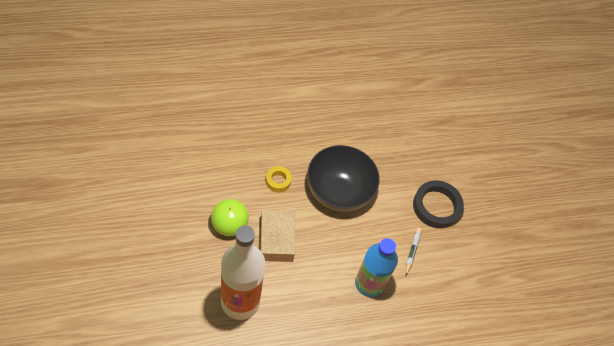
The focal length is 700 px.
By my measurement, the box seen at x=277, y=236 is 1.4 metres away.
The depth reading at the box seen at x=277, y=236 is 1.4 metres.
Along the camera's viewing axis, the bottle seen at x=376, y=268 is 1.29 metres out.
